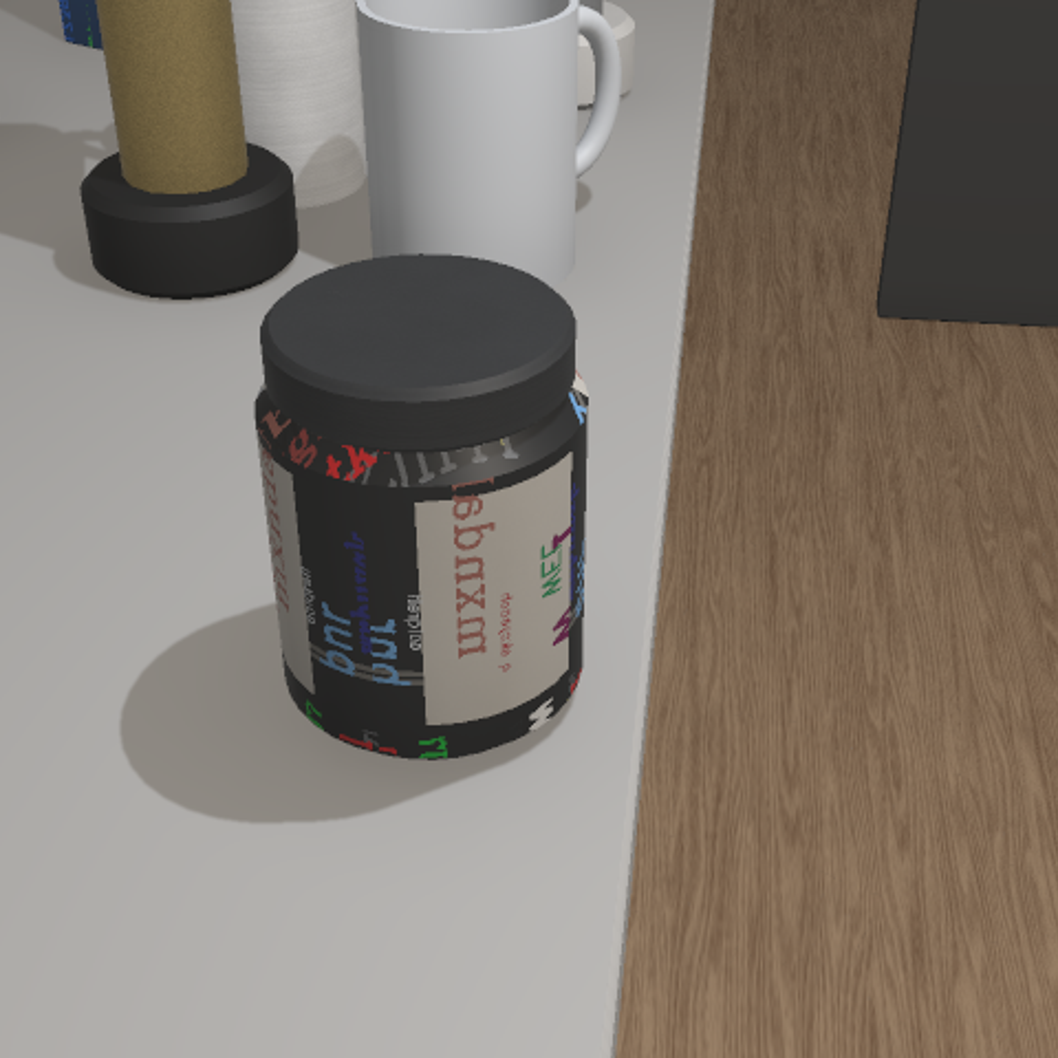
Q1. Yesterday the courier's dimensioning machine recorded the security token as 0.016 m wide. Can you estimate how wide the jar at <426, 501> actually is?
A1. 0.069 m

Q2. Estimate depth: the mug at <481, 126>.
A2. 0.527 m

